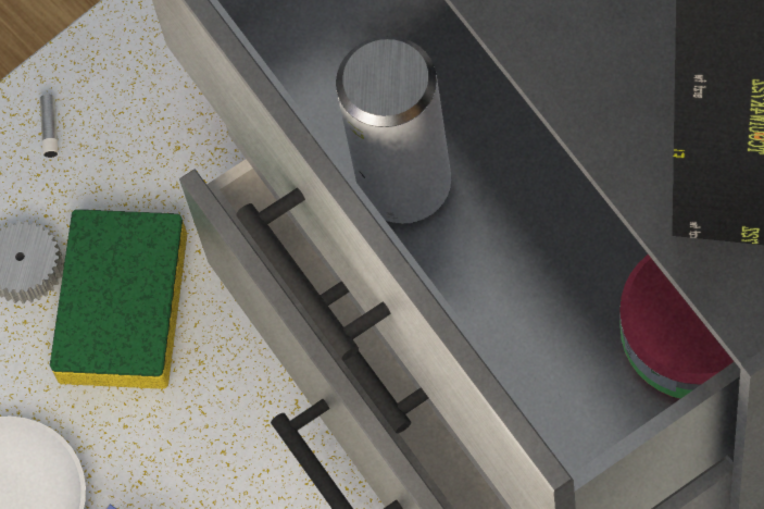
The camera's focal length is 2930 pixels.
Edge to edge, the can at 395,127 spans 0.05 m.
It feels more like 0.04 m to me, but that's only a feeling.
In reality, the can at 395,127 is 0.05 m wide.
